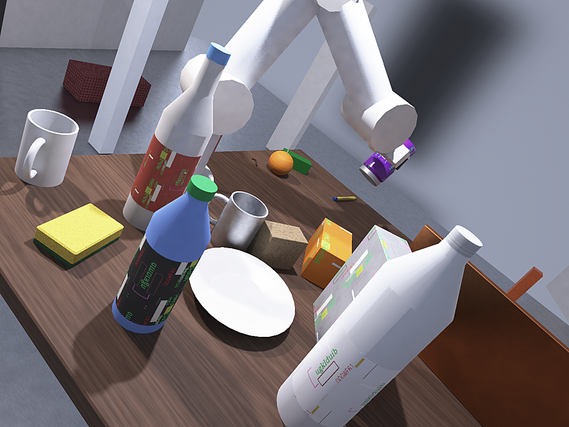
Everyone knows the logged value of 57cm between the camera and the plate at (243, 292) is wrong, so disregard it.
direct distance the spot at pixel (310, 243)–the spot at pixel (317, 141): 447cm
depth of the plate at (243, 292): 64.3cm
